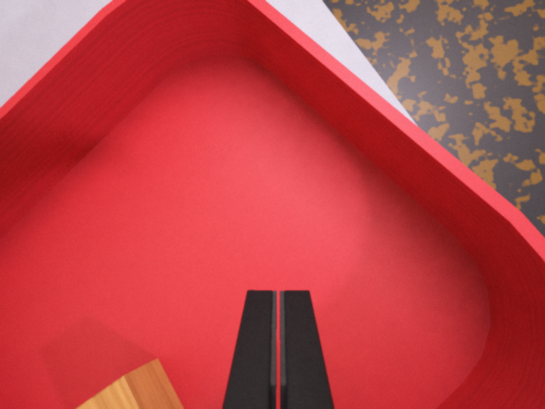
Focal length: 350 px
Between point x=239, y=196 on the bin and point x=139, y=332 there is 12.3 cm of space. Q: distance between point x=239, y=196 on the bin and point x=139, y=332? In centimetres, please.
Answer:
12.3 cm
